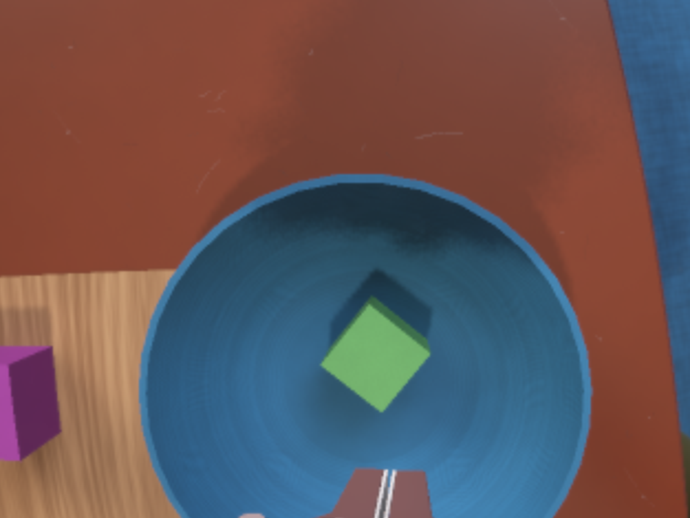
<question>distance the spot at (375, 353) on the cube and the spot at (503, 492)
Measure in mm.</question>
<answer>Going straight from the spot at (375, 353) on the cube to the spot at (503, 492) covers 78 mm.</answer>
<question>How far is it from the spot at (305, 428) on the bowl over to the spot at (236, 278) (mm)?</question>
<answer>From the spot at (305, 428) on the bowl to the spot at (236, 278) it is 72 mm.</answer>
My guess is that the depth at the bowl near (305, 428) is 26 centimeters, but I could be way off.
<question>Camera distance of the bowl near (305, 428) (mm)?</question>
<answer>In camera coordinates, the bowl near (305, 428) has a depth of 283 mm.</answer>
